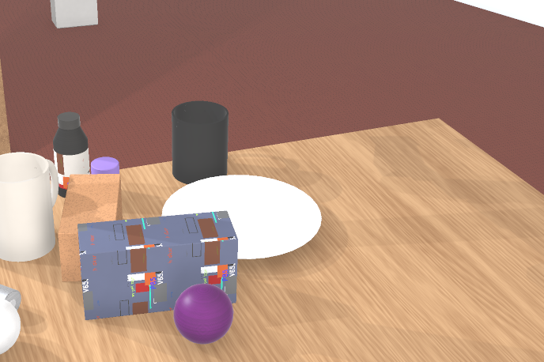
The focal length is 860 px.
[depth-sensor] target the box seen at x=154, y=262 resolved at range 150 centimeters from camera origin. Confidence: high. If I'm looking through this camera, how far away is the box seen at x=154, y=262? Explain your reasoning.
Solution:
Distance = 150.0 cm (as stated)
So the depth is 150.0 cm.
